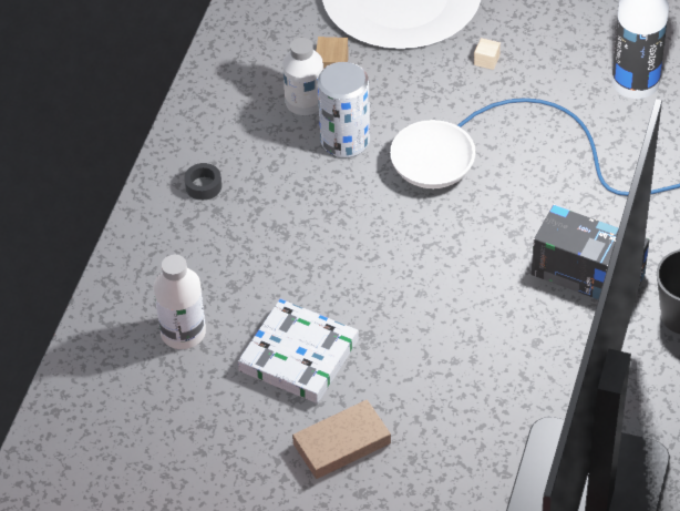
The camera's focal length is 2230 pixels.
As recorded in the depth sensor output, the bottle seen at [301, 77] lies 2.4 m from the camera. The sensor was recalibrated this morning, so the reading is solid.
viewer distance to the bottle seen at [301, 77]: 2.4 m
